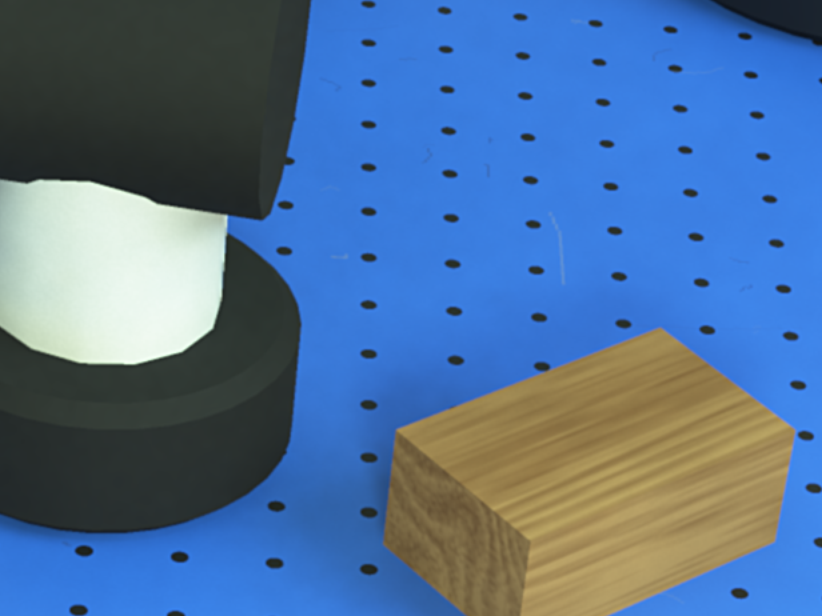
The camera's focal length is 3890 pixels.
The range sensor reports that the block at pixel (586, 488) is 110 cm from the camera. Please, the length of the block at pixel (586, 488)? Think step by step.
Distance from the camera ~ 110.0 cm (as stated)
Edges: (407, 564), (764, 406)
Apparent size = sqrt((764 - 407)**2 + (564 - 406)**2) = 390 px
Physical size = distance from the camera * apparent size / focal length = 110.0 * 390 / 3890 = 11.0 cm
